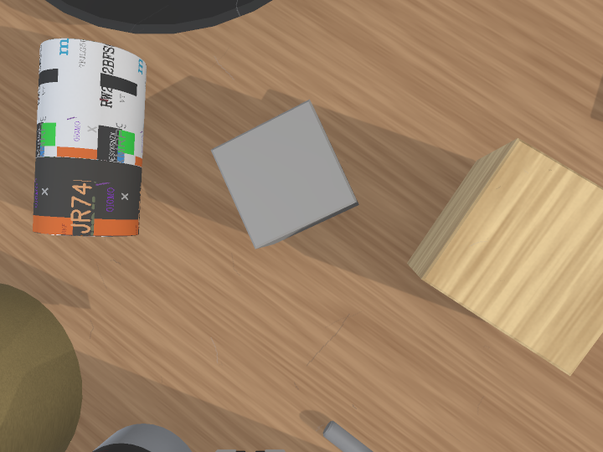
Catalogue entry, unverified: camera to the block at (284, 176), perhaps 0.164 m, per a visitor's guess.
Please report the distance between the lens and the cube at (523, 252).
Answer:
approximately 0.106 m
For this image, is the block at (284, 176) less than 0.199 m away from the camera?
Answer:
yep
